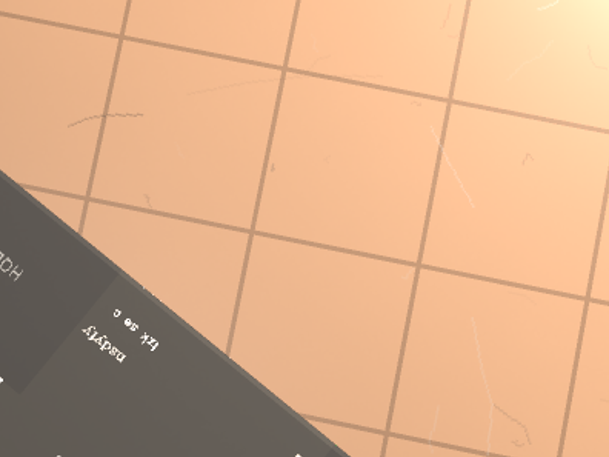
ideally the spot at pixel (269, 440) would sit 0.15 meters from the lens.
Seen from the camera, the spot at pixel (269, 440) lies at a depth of 0.22 meters.
